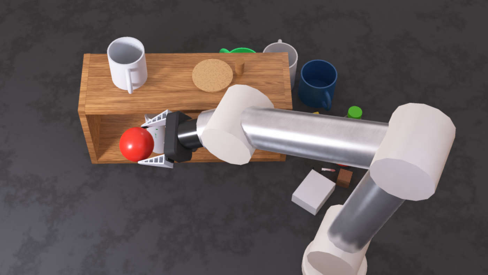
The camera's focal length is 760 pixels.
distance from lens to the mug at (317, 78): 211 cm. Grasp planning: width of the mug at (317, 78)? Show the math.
Distance from the camera = 211.0 cm (your figure)
Edge pixels: (299, 80), (334, 87)
Apparent size = √((334 - 299)² + (87 - 80)²) = 36 px
Physical size = distance from the camera × apparent size / focal length = 211.0 × 36 / 760 = 10.0 cm
